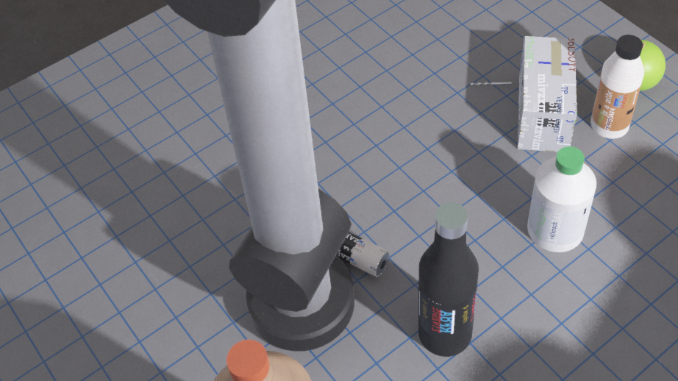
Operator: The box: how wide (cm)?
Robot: Looks like 7 centimetres.
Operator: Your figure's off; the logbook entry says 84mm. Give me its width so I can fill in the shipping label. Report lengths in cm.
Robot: 8.4 centimetres wide.
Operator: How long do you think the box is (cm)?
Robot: 17.9 centimetres end to end.
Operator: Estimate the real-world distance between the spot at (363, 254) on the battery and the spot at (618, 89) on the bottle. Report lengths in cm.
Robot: Straight line: 44.6 centimetres.
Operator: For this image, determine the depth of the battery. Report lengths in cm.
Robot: Depth: 127.5 centimetres.
